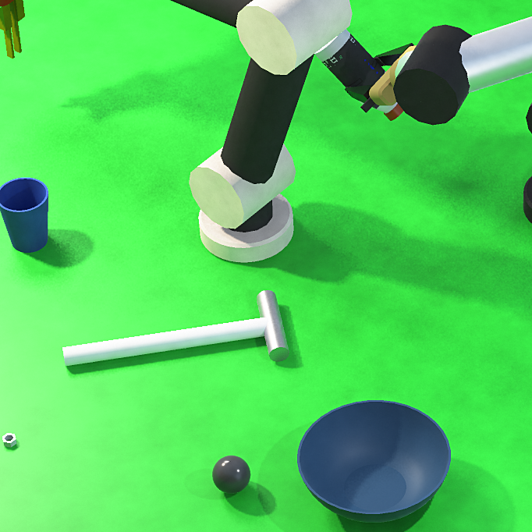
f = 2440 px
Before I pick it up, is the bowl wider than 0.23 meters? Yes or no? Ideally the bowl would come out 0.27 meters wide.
No.
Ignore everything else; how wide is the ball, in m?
Roughly 0.05 meters.
